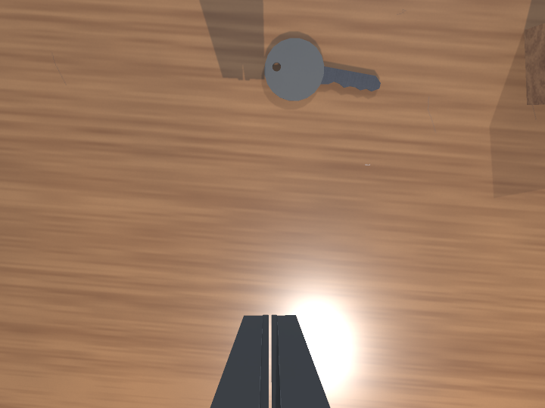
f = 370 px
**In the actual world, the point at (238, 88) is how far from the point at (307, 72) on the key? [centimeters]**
about 3.3cm

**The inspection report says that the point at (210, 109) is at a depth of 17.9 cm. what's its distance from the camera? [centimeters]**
17.9cm

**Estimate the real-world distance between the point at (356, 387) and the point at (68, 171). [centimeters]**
about 19.6cm

